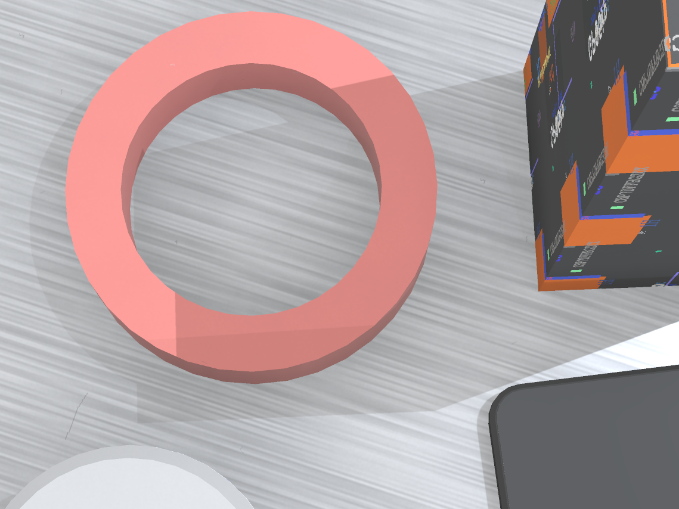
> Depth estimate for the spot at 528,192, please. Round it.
54 centimetres
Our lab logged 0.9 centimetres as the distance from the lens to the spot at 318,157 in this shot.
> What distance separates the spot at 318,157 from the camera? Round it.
About 54 centimetres, going by the photo. Is 0.9 centimetres a typo?
